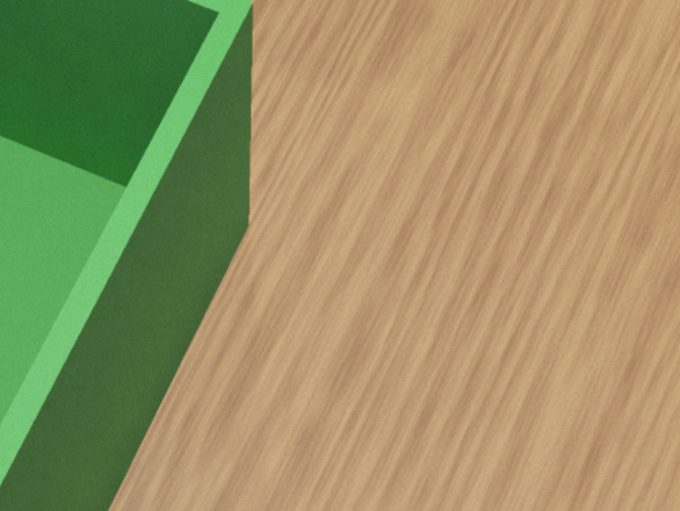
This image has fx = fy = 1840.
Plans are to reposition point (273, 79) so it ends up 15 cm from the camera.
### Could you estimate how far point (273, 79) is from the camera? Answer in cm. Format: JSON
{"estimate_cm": 31.3}

